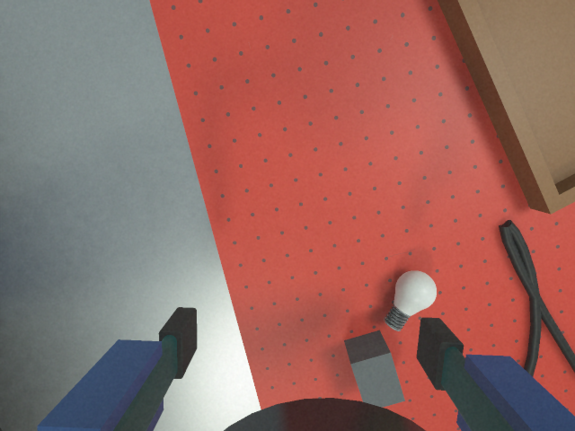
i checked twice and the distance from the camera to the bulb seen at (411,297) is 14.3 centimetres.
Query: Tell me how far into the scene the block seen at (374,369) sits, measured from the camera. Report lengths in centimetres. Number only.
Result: 14.7
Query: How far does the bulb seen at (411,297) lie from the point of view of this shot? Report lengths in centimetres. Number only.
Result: 14.3
